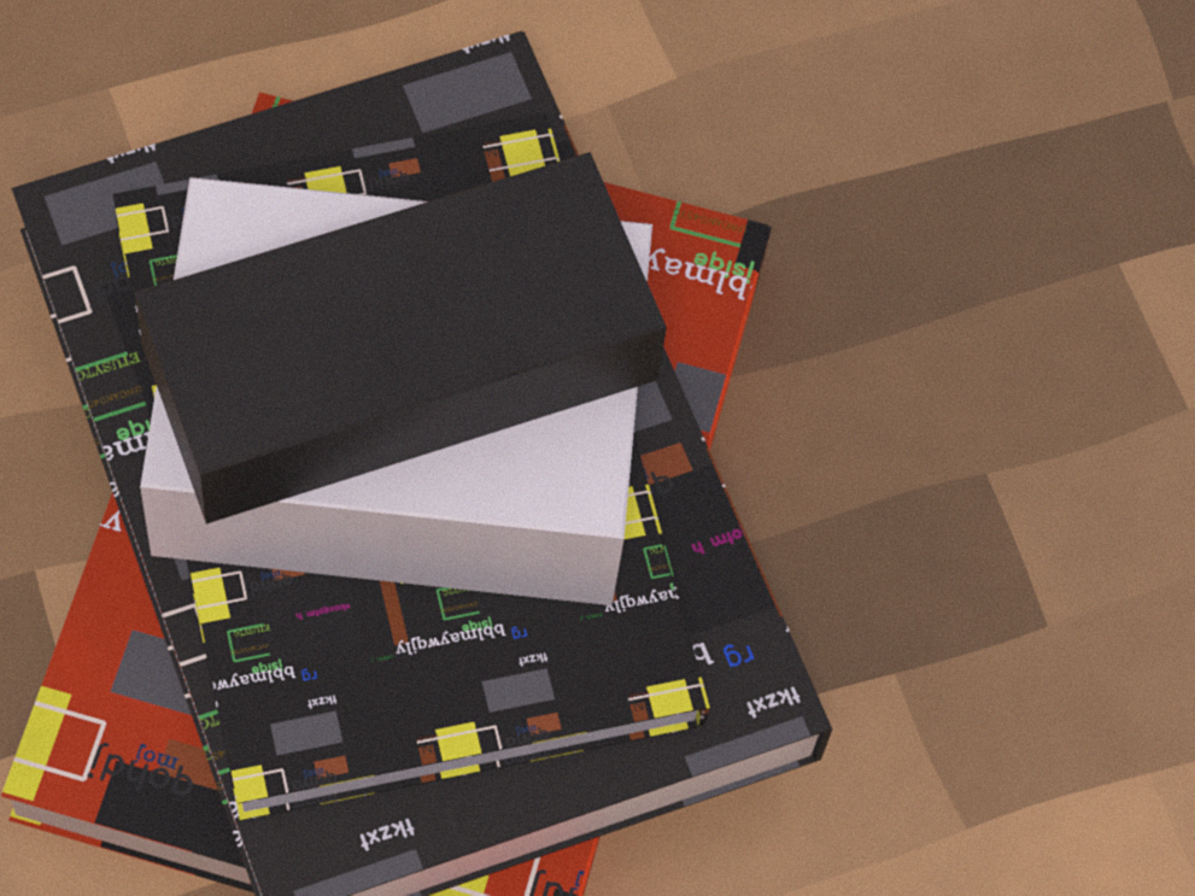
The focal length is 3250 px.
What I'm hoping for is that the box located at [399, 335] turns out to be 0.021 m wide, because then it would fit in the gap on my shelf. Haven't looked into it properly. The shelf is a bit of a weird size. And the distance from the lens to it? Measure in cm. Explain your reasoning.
True span: about 6.4 cm
Endpoints: (367, 221), (440, 448)
Apparent span = sqrt((440 - 367)^2 + (448 - 221)^2) = 238 px
Depth = focal length * true span / apparent span = 3250 * 6.4 / 238 = 87.4 cm
